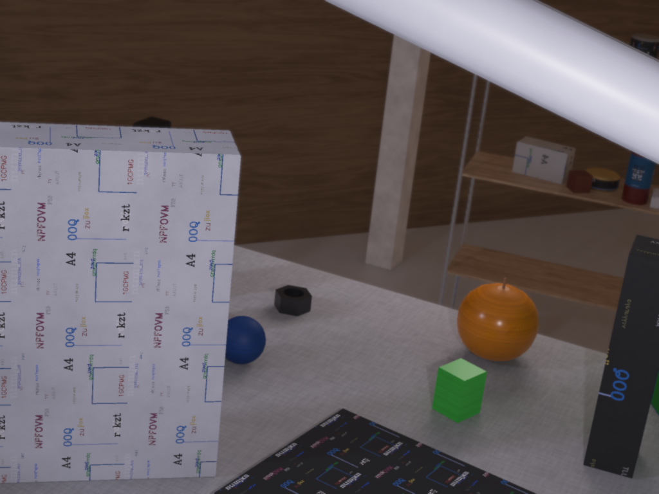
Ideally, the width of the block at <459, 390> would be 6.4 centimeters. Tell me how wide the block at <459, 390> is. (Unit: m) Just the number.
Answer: 0.041
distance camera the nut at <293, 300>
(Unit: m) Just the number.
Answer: 1.15
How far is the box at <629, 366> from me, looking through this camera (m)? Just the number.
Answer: 0.915
